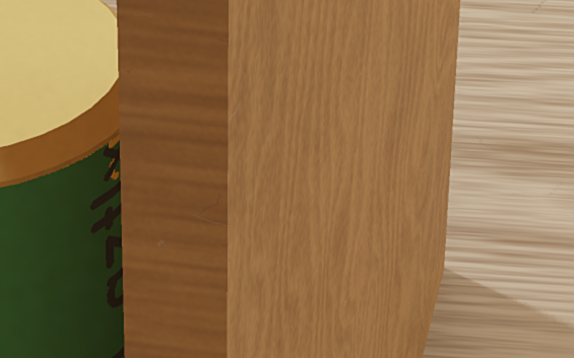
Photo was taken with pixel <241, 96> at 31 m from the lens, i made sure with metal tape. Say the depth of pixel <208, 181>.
31.2 cm or so.
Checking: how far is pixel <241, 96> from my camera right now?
Roughly 31.4 cm. The 31 m figure must have the wrong number or unit.
